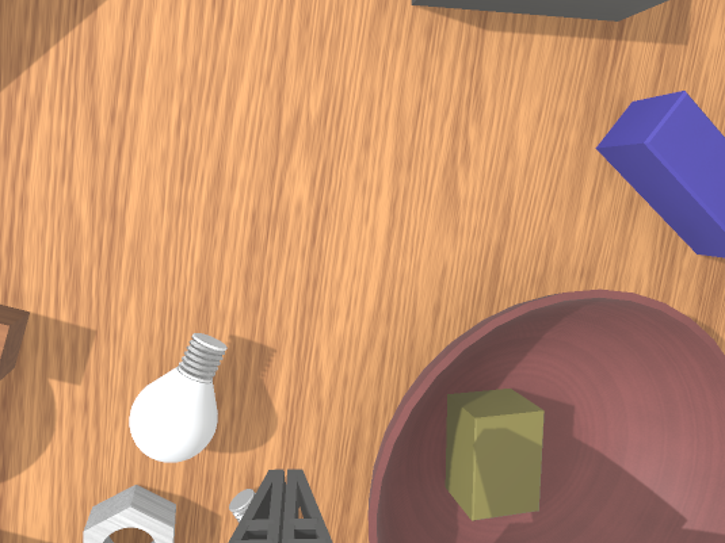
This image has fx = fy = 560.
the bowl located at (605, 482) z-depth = 26.6 cm
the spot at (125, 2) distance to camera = 19.4 cm
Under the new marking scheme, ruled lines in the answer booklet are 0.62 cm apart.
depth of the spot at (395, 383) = 24.1 cm
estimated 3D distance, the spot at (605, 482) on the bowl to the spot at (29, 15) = 30.4 cm
